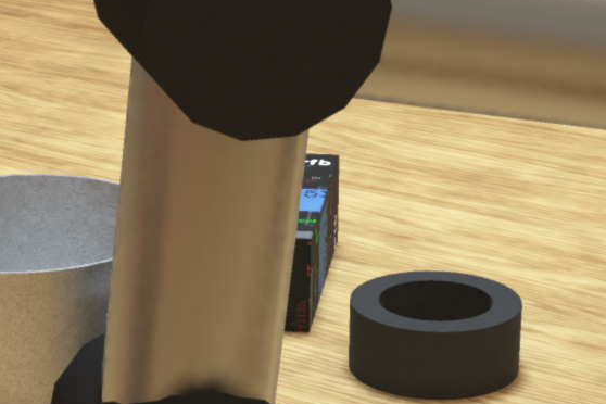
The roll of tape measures 0.11m across.
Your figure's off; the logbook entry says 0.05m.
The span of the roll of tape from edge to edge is 0.05m.
